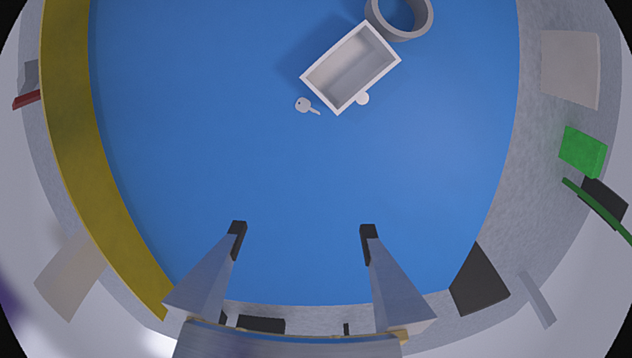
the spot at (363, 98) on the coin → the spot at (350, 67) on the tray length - 5.3 centimeters
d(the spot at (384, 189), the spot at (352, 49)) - 25.4 centimeters
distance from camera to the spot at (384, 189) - 38.6 centimeters
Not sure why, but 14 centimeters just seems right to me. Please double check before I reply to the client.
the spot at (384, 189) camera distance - 38.6 centimeters
